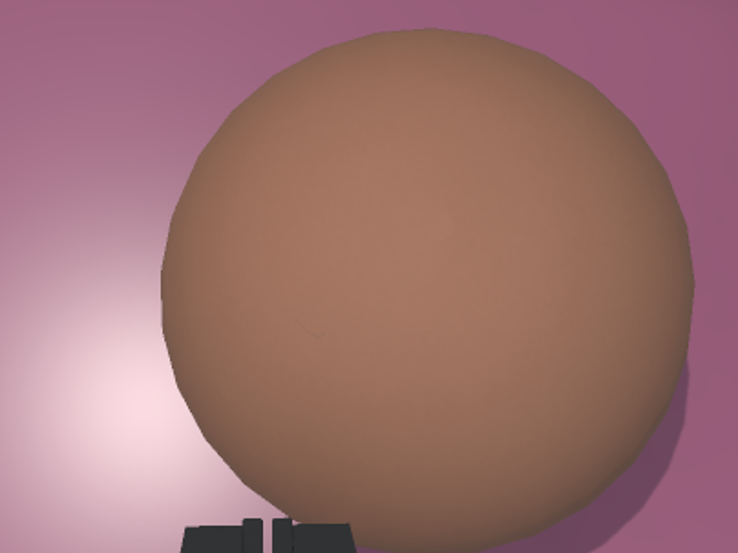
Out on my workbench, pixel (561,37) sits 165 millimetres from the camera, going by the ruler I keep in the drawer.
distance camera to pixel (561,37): 165 millimetres
